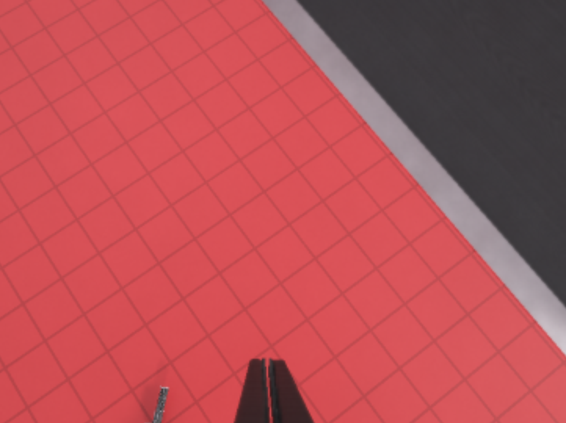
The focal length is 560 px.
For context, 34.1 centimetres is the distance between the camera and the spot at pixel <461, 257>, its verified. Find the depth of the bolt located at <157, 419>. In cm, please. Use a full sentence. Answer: The camera depth at the bolt located at <157, 419> is 29.5 centimetres.
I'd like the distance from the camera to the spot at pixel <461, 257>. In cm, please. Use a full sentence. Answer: The spot at pixel <461, 257> has a depth from the camera of 34.1 centimetres.
